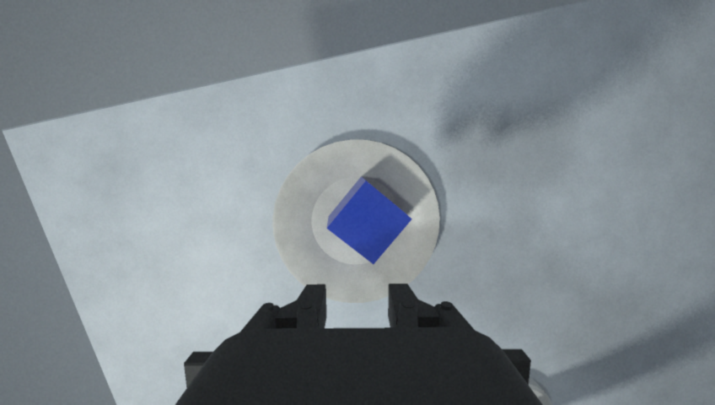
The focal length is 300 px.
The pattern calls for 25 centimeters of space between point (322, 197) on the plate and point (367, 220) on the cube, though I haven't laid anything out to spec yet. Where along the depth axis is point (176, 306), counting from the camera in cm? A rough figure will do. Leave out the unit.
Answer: 30
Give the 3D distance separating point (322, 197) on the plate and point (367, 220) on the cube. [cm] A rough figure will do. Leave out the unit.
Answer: 6
